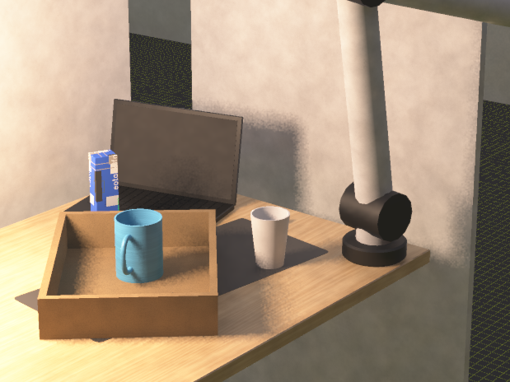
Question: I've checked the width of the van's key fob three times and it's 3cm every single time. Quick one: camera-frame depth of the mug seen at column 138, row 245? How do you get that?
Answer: Actual size ≈ 14.1 cm
Opposite edges: (138, 209), (138, 282)
Size in pixels = 282 - 209 = 73 px
Focal length ≈ 1420 px
Distance from the camera = focal length × actual size / size in pixels = 1420 × 14.1 / 73 = 274.3 cm
